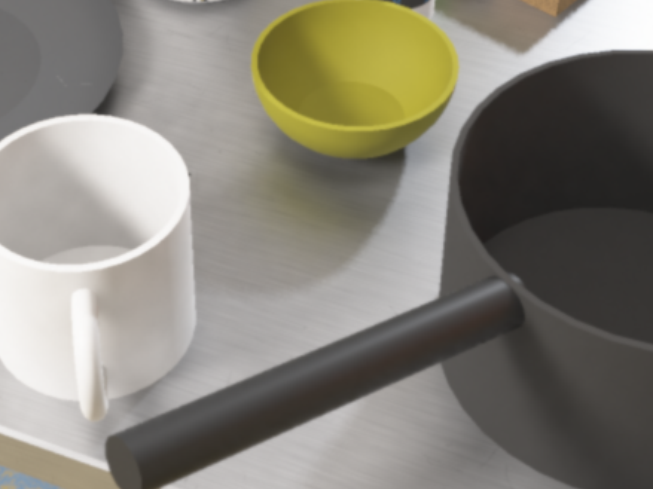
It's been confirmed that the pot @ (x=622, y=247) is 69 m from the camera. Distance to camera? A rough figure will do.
It looks closer to 69cm, so I'd double-check that 69 m.
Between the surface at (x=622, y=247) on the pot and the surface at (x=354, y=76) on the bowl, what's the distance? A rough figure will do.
About 17cm.
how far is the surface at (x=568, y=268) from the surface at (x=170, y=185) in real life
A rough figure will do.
About 19cm.
